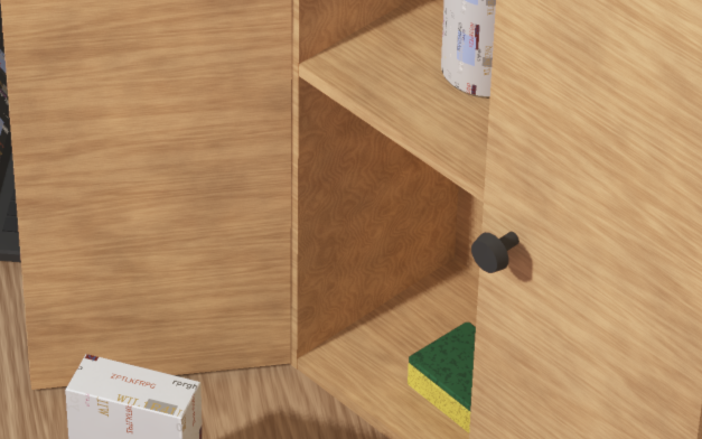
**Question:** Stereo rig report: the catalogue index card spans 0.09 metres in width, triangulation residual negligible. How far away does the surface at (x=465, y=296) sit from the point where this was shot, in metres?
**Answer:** Approximately 2.37 metres.

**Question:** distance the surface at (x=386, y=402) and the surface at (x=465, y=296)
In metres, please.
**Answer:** Approximately 0.13 metres.

